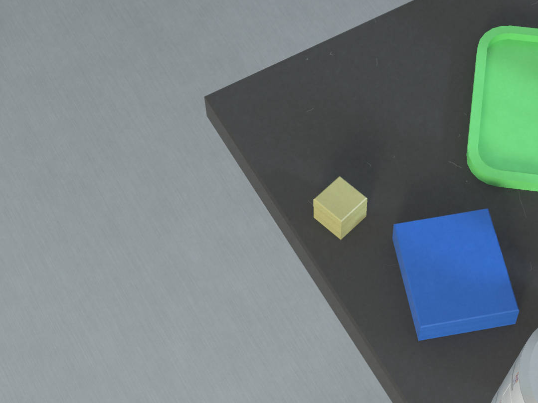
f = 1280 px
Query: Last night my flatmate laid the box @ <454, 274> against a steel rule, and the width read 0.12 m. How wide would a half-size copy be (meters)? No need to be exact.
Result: 0.06 m
